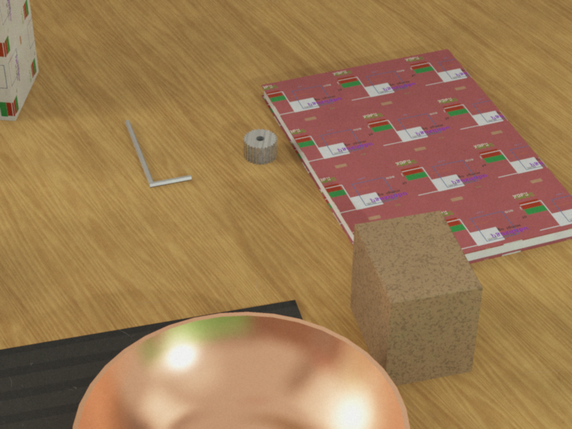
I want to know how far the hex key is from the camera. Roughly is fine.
It's about 39 inches away.
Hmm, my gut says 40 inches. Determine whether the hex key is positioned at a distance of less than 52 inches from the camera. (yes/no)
yes
